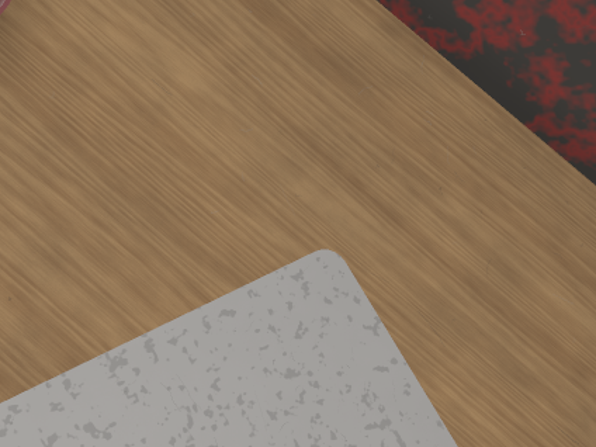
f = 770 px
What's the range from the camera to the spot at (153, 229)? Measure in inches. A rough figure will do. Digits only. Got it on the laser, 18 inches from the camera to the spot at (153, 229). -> 18
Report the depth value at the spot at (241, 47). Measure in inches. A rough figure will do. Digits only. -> 21
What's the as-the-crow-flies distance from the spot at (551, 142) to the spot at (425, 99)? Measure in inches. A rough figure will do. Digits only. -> 5
